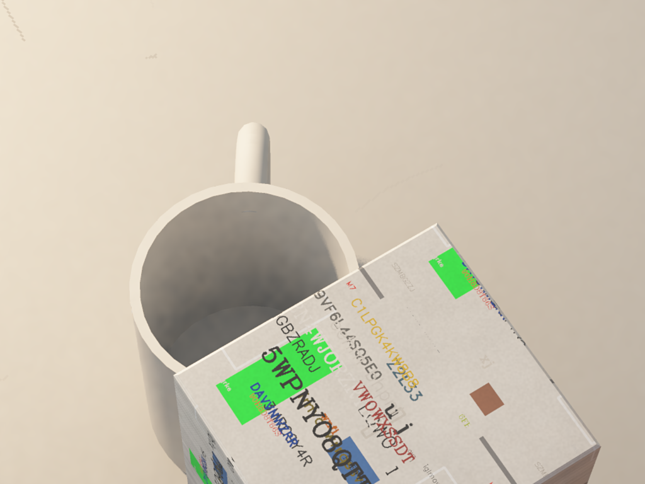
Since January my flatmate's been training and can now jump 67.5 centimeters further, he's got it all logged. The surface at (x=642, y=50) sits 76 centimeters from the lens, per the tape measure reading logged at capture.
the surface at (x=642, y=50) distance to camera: 76 centimeters
